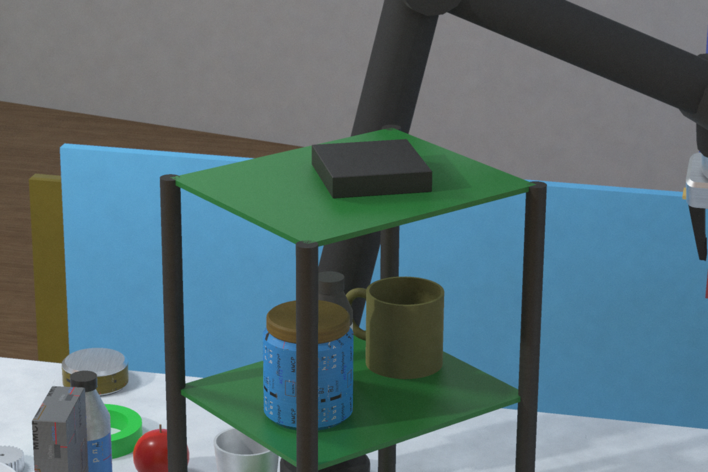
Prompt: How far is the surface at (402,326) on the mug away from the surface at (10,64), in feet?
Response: 14.1

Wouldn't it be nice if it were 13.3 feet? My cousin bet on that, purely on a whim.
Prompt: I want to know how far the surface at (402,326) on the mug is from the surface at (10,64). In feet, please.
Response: 14.1

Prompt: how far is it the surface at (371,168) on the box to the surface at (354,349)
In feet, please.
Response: 0.9

